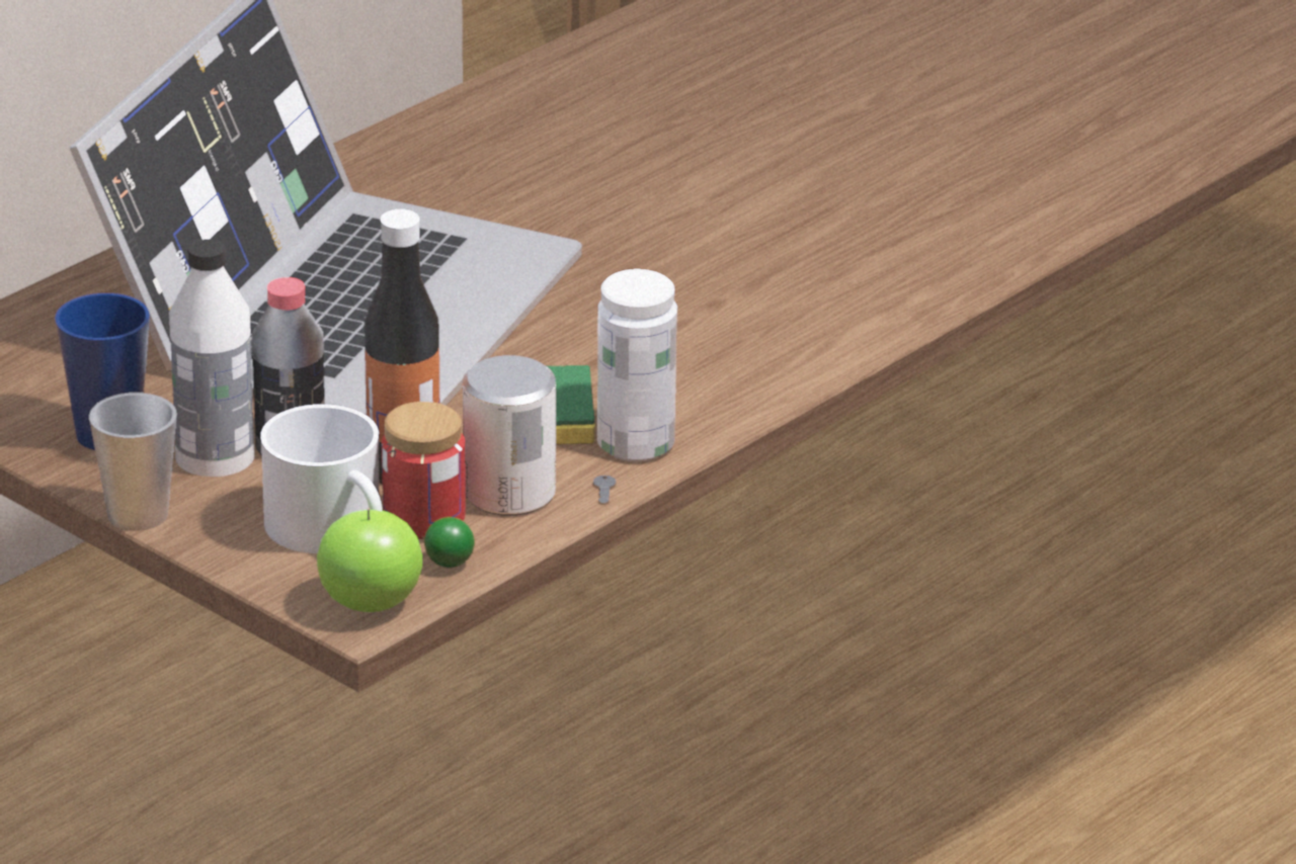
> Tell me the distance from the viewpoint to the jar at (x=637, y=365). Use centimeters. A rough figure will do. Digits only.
397
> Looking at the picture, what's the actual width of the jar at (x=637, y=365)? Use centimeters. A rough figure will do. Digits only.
6
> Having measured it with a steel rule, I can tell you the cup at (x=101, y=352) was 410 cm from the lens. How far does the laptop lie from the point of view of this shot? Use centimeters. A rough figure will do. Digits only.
444
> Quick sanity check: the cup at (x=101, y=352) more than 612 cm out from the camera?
nope
